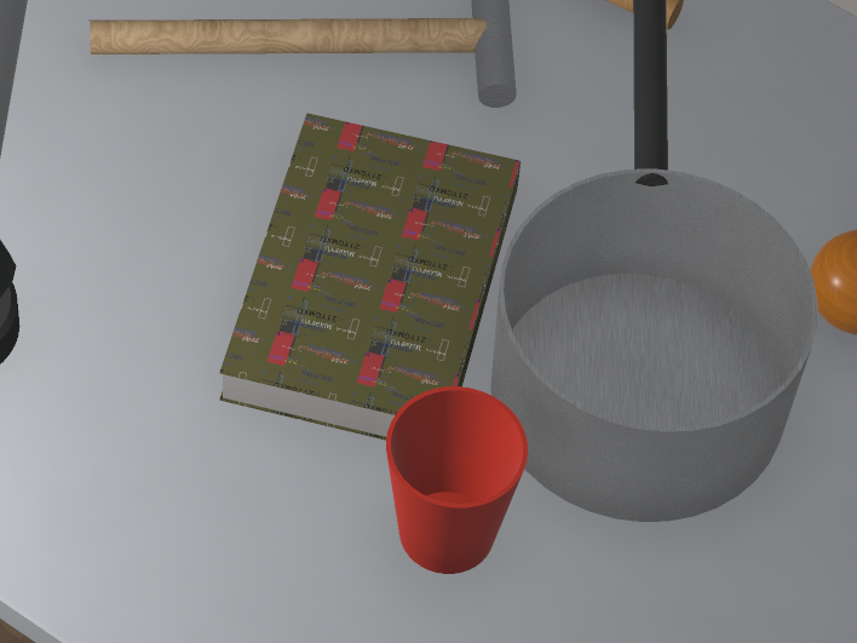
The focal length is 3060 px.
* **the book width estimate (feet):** 0.5
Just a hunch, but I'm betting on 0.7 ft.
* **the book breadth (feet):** 0.5
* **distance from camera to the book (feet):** 6.7
